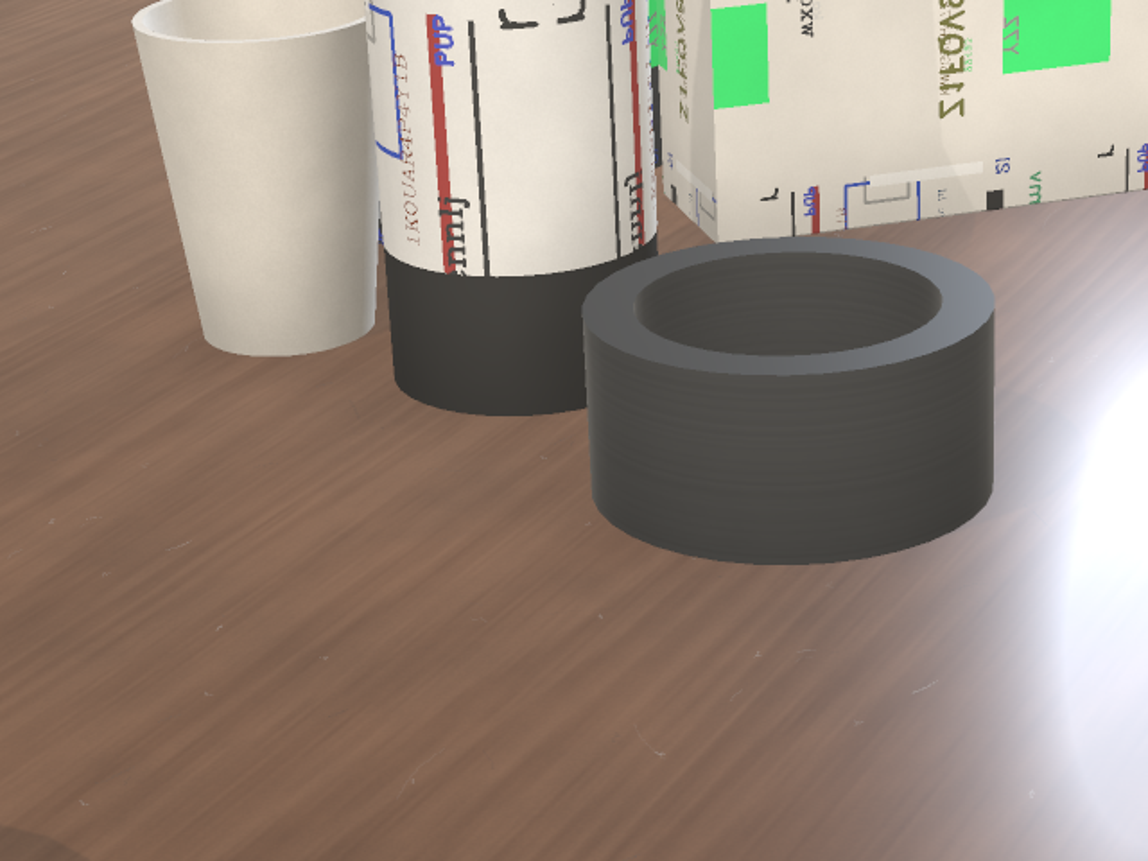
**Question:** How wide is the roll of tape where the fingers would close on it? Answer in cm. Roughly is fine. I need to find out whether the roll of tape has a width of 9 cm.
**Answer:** 10

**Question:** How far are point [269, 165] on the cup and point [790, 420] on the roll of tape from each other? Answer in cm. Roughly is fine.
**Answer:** 20

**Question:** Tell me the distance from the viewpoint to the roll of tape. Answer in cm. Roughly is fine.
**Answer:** 65

